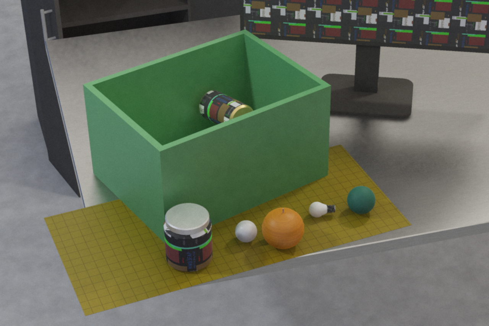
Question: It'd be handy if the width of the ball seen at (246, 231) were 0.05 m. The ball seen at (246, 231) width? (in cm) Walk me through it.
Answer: Depth: about 207.9 cm
Edges: (235, 231), (256, 231)
Size in the image = 256 - 235 = 21 px
Focal length: about 1080 px
Physical size = depth * size in the image / focal length = 207.9 * 21 / 1080 = 4.0 cm
